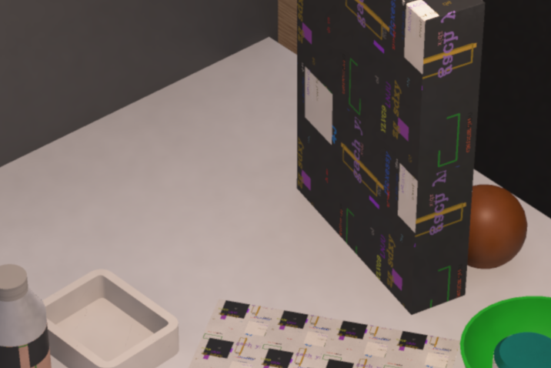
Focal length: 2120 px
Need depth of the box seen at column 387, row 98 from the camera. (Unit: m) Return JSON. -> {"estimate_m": 1.7}
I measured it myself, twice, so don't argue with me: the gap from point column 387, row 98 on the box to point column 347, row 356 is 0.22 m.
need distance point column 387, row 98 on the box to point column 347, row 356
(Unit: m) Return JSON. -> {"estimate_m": 0.22}
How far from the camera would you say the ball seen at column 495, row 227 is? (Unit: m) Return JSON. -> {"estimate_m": 1.8}
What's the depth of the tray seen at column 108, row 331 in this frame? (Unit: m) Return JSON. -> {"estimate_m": 1.78}
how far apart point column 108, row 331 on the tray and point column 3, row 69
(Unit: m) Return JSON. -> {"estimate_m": 0.28}
